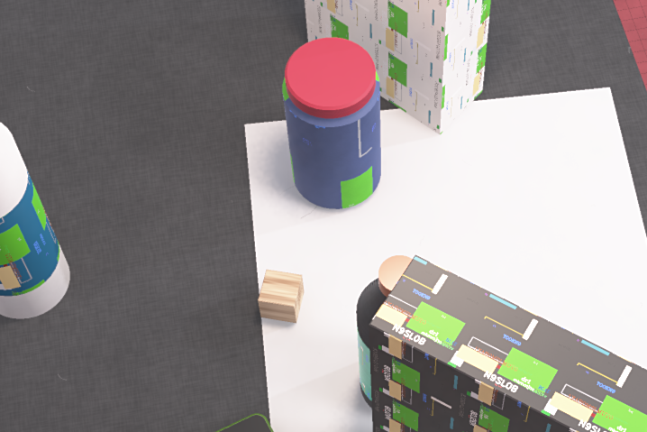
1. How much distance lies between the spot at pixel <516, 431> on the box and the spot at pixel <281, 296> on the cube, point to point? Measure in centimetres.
35.1cm
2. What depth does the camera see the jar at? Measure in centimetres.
It's about 106.8cm away.
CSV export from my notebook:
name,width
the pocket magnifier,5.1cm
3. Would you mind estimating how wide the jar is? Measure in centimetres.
I'd estimate 7.6cm.
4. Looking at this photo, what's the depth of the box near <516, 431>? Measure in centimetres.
It's about 81.3cm away.
